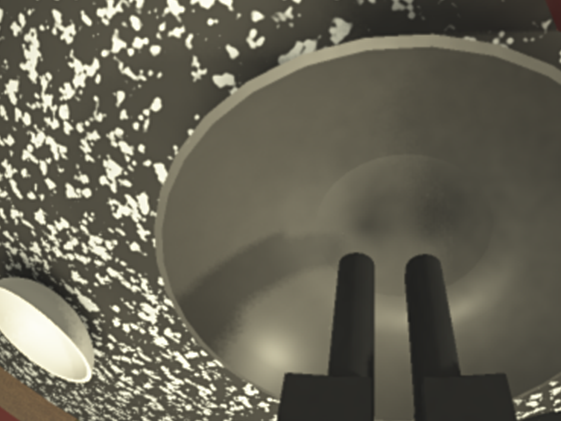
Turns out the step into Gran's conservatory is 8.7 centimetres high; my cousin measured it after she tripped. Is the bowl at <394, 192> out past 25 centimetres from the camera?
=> no
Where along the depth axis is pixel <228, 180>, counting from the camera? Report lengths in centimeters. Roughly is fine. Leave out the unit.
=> 15
